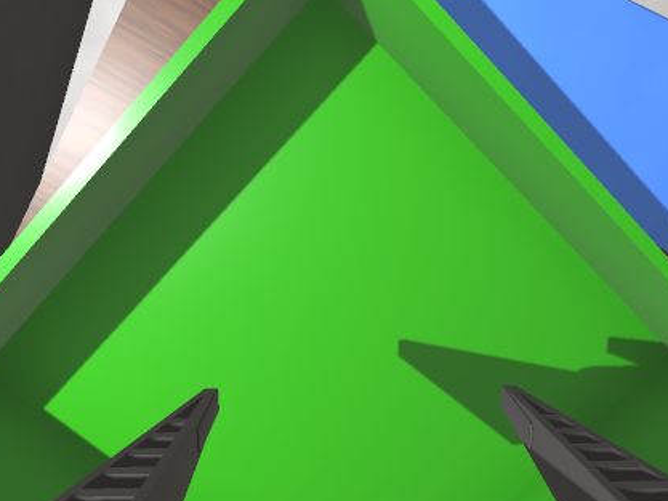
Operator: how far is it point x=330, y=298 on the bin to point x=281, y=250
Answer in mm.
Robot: 41mm
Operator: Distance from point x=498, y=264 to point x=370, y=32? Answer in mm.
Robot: 149mm
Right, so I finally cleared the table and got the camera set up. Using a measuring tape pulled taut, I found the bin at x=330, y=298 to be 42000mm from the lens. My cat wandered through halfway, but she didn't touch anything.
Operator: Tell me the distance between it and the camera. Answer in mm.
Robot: About 285mm, going by the photo. Is 42000mm a typo?
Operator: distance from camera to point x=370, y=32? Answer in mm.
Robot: 254mm
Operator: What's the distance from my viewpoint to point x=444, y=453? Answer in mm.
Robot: 308mm
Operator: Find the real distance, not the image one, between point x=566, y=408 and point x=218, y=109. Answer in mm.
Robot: 279mm
